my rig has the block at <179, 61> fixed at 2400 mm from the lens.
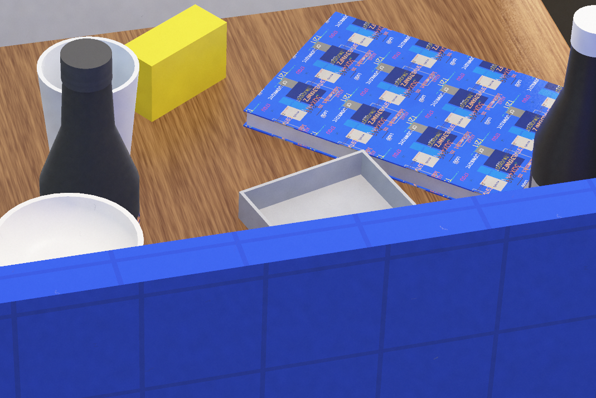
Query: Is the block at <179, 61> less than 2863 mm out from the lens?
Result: yes
